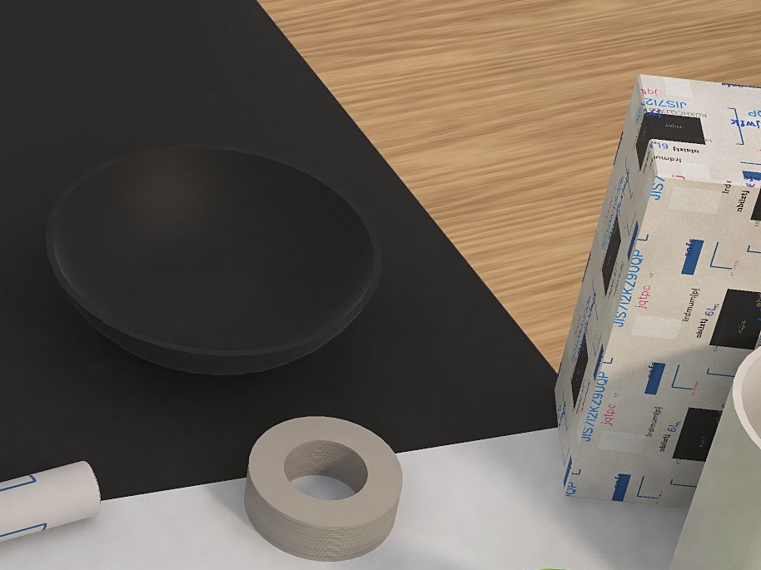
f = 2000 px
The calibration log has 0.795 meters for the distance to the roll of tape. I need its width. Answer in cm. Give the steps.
Depth = 79.5 cm (as stated)
Opposite edges: (247, 473), (397, 504)
Size in the image = √((397 - 247)² + (504 - 473)²) = 153 px
Actual size = depth × size in the image / focal length = 79.5 × 153 / 2000 = 6.1 cm
